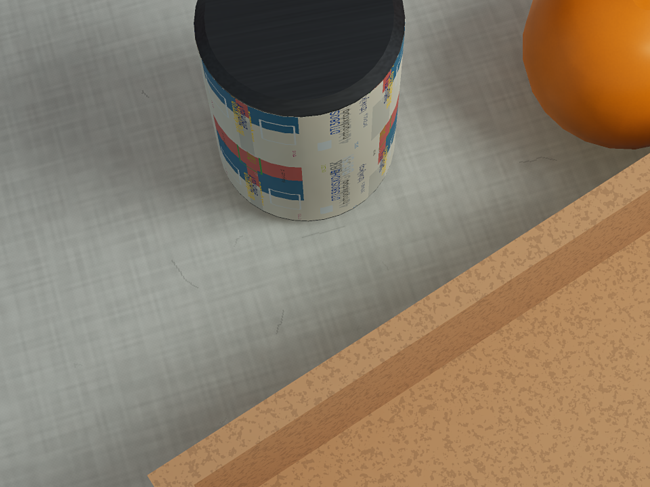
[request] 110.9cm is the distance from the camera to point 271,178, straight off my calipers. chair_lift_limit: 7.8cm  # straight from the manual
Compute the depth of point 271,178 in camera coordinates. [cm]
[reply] The answer is 110.9cm.
